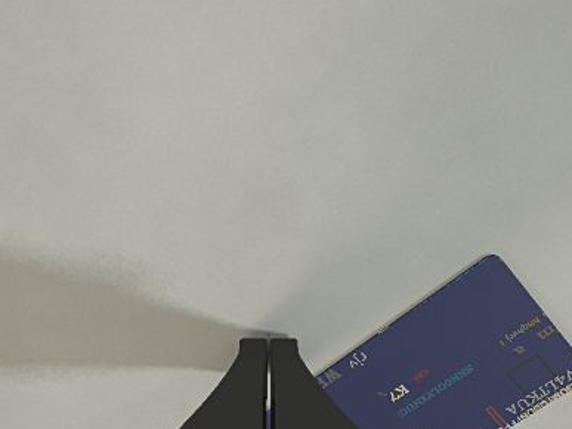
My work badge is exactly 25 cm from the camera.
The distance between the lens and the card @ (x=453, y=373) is 16.3 cm.
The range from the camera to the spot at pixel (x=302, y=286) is 14.9 cm.
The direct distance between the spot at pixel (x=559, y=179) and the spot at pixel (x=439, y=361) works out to 5.9 cm.
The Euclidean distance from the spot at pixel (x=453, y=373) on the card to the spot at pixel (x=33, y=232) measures 12 cm.
